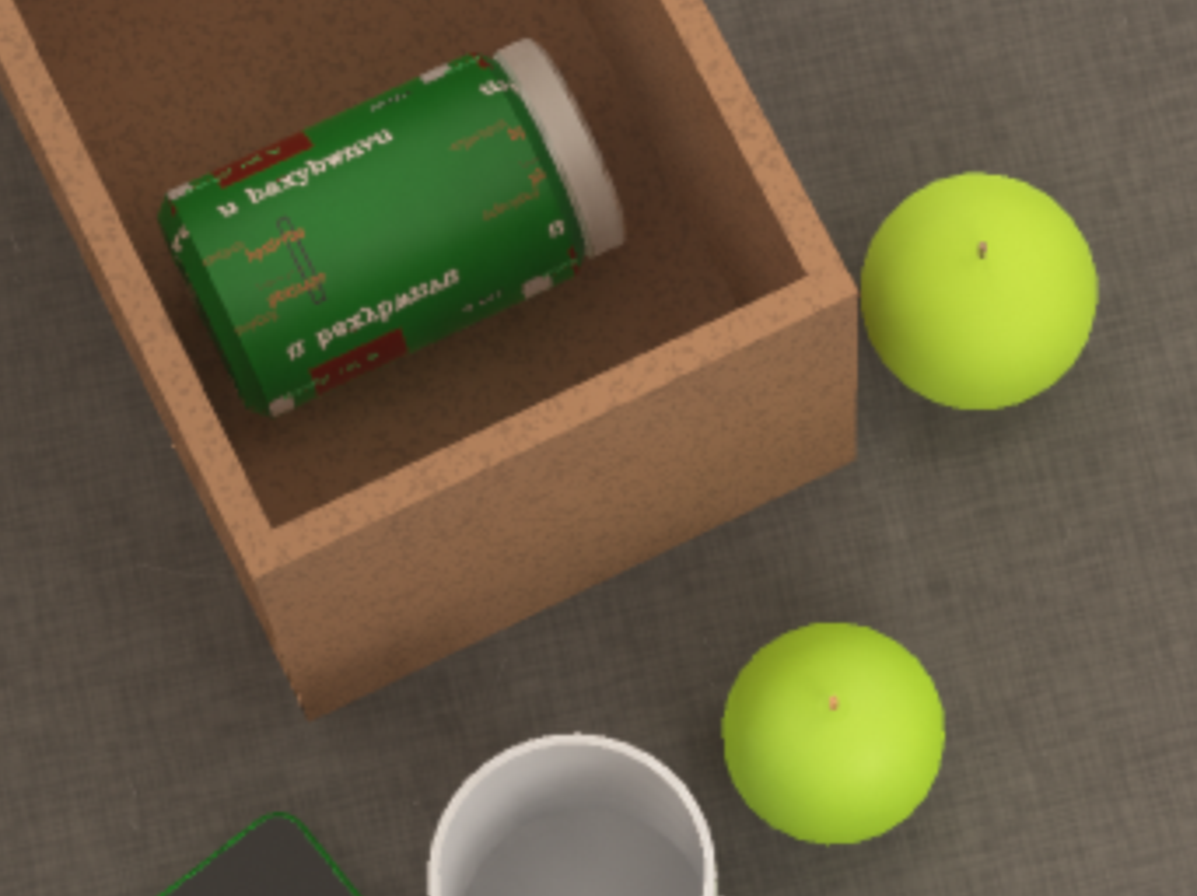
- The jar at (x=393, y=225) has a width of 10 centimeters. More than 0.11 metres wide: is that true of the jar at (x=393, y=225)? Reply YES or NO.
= NO
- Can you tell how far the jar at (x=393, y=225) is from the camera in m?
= 2.05
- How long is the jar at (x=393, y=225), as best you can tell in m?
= 0.17
